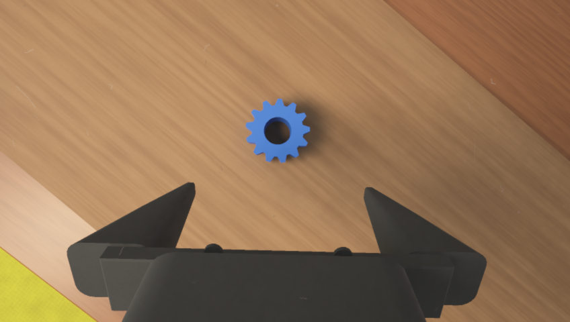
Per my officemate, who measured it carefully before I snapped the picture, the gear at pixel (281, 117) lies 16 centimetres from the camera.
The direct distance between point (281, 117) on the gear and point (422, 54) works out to 7.8 centimetres.
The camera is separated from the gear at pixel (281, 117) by 16 centimetres.
